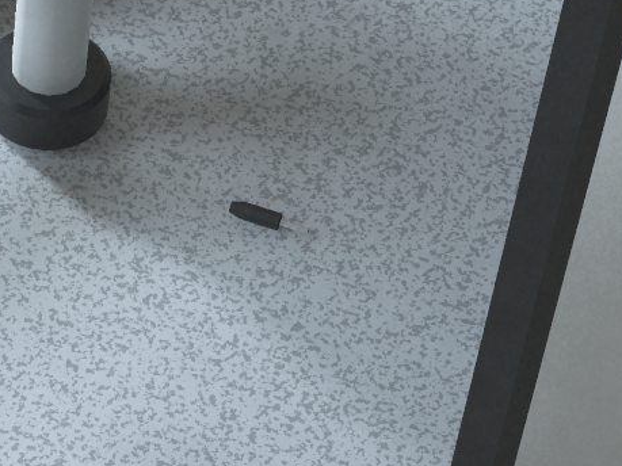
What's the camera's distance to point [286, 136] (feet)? 7.2
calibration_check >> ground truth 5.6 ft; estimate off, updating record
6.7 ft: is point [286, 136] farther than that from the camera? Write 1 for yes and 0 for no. 0
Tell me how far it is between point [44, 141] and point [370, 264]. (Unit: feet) 0.5
